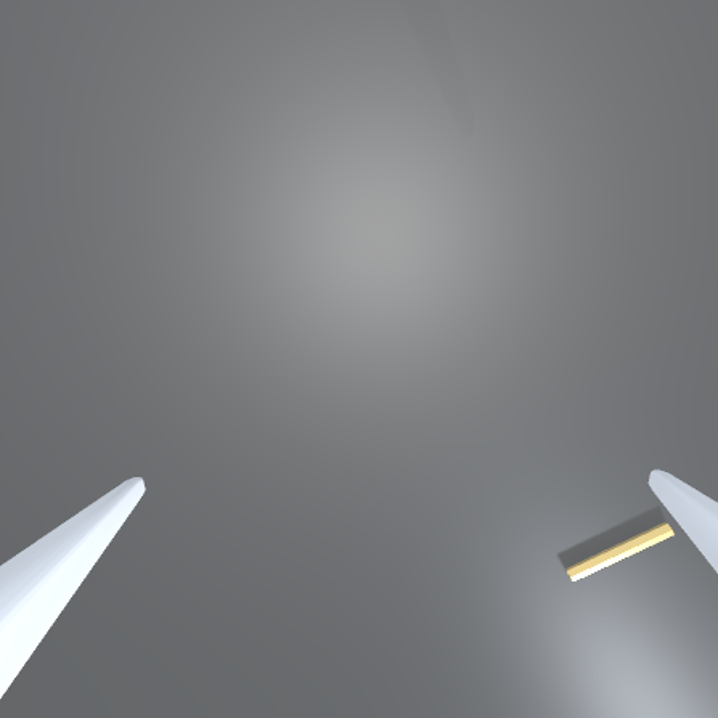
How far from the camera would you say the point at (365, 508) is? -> 5.4 inches
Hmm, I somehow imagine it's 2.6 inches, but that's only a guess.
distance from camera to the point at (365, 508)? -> 5.4 inches
